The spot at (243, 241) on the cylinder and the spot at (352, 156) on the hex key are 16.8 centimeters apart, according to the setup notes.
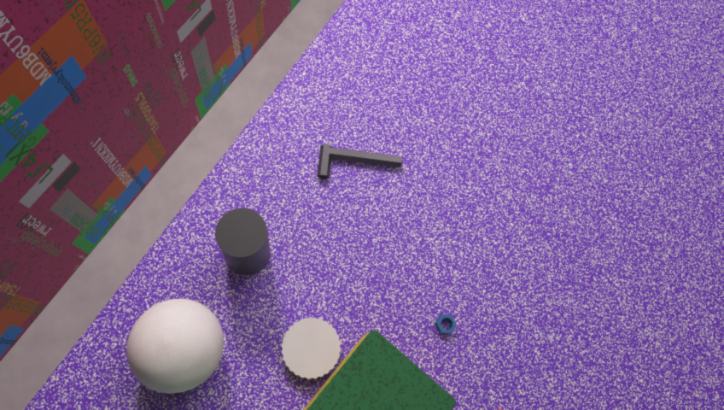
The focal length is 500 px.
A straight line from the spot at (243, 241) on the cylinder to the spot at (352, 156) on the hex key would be 16.8 centimeters long.
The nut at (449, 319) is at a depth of 50.8 centimeters.
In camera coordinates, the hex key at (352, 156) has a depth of 54.7 centimeters.
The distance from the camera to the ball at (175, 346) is 39.9 centimeters.
